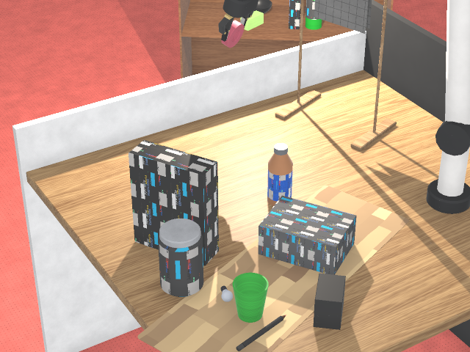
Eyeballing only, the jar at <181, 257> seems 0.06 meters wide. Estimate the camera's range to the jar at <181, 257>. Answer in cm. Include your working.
True size: about 8.4 cm
Edge pixels: (158, 258), (202, 256)
Apparent size = sqrt((202 - 158)^2 + (258 - 256)^2) = 44 px
Focal length: about 1000 px
Distance = focal length * true size / apparent size = 1000 * 8.4 / 44 = 190.9 cm
